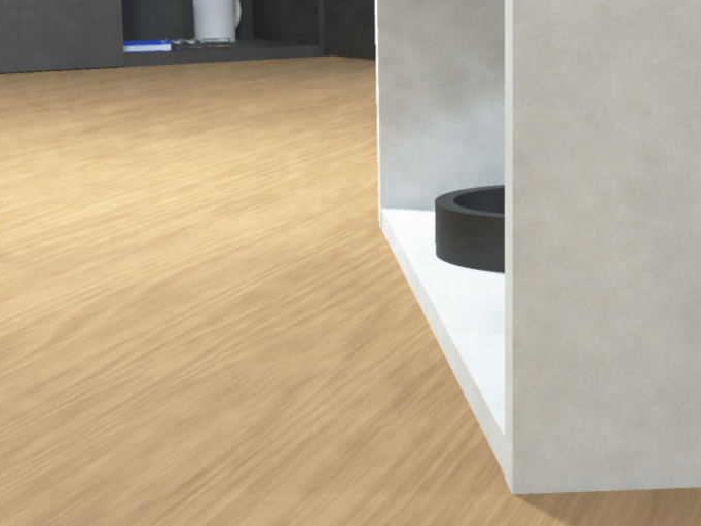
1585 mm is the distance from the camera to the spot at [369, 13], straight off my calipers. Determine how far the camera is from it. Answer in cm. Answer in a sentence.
That's given as 158.5 centimetres.

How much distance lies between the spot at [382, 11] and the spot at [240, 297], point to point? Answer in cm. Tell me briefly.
Straight line: 15.6 centimetres.

